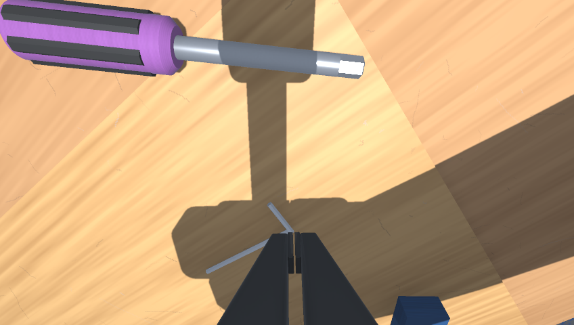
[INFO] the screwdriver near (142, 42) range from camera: 9.9 centimeters
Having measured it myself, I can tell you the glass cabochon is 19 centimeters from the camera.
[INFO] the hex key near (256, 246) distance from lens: 16.8 centimeters
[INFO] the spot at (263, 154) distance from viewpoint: 14.3 centimeters
